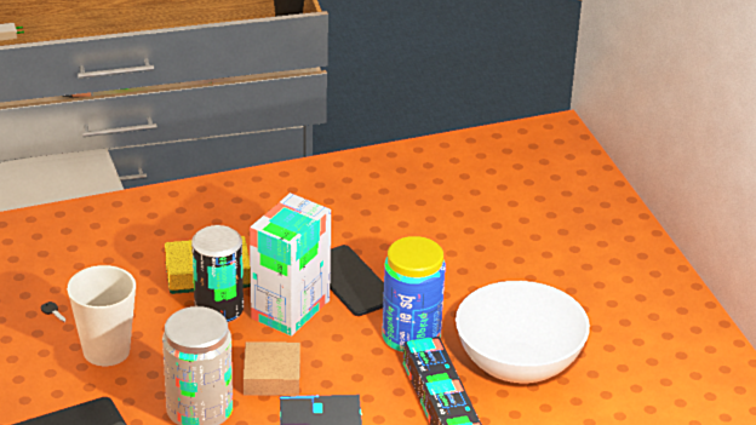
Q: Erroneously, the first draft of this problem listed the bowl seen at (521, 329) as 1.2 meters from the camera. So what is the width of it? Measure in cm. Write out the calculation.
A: Depth ≈ 255.5 cm
Edge pixels: (458, 331), (588, 331)
Size in pixels = 588 - 458 = 130 px
Focal length ≈ 1970 px
Physical size = depth * size in pixels / focal length = 255.5 * 130 / 1970 = 16.9 cm
